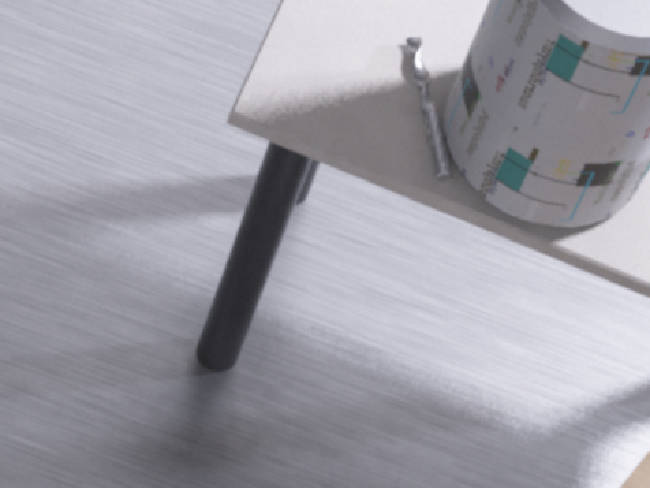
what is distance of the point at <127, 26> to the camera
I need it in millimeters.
1446
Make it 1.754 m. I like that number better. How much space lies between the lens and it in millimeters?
1446
